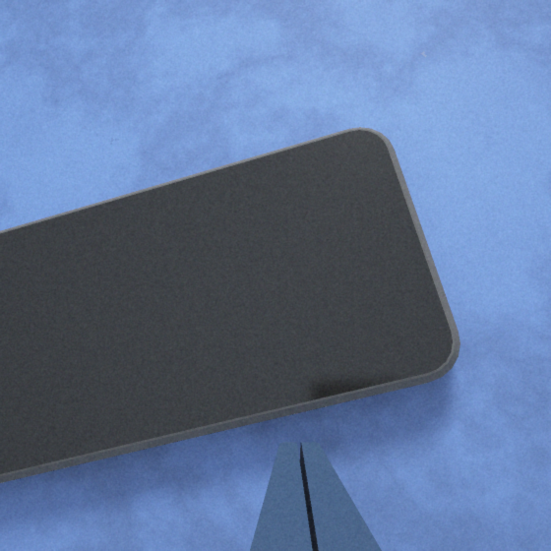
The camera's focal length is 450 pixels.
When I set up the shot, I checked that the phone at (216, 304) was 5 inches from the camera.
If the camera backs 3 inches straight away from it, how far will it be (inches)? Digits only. 8
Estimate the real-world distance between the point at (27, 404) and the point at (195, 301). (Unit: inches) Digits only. 2
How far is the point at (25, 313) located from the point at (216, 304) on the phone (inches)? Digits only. 2
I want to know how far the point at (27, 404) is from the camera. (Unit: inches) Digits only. 5
